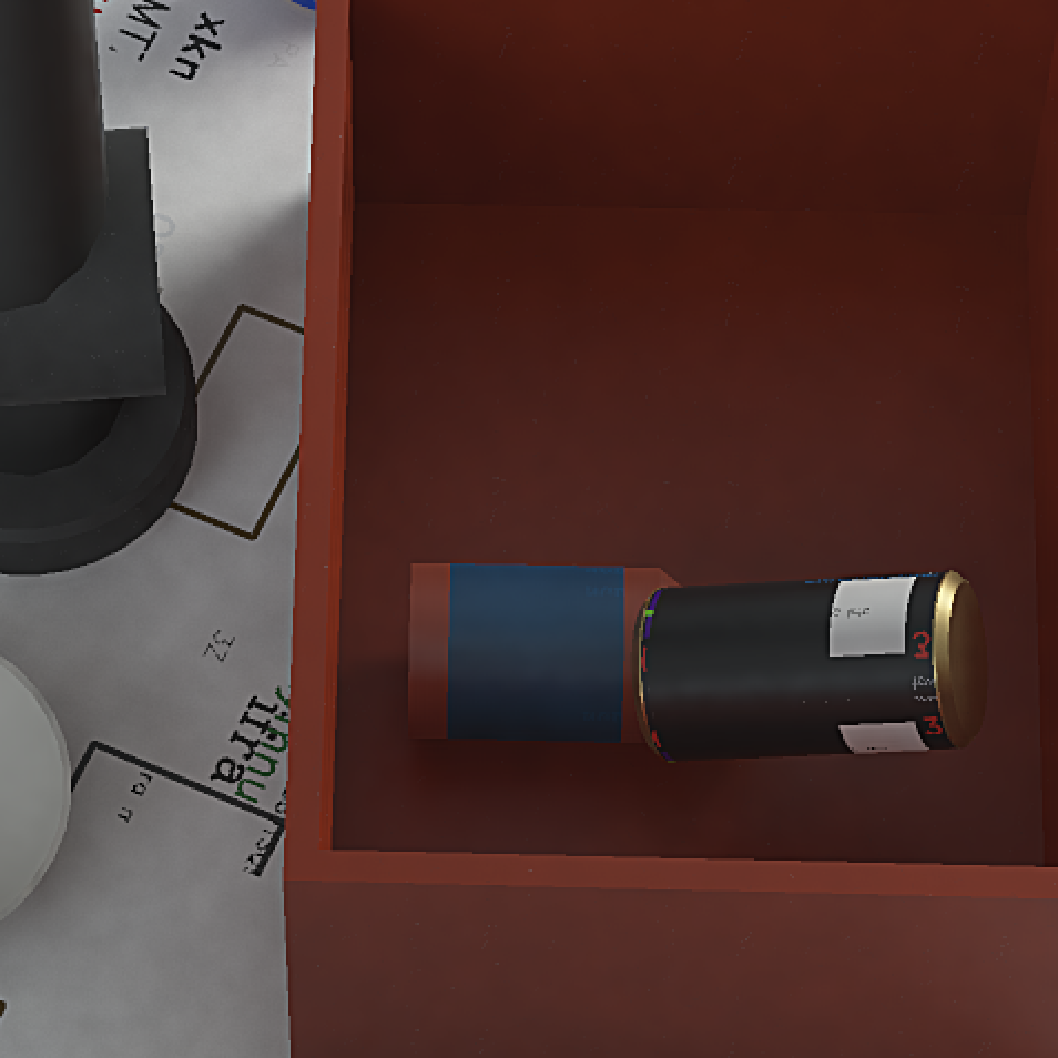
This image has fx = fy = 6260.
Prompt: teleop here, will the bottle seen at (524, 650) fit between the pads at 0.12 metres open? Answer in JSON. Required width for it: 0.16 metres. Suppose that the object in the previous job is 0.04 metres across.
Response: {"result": true}

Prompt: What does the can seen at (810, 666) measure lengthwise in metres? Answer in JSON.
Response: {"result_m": 0.13}

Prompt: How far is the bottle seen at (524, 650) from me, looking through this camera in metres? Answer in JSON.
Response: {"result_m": 2.39}

